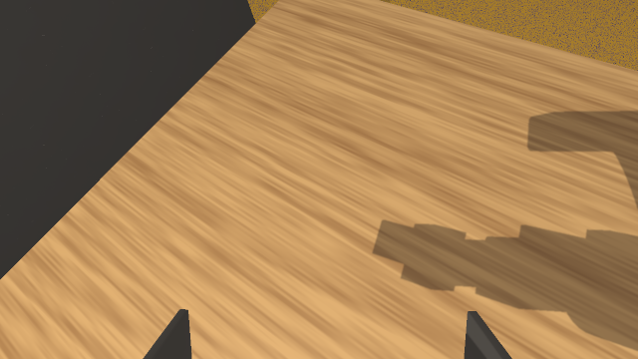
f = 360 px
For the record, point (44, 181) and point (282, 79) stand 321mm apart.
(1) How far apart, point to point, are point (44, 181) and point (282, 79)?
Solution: 321mm.
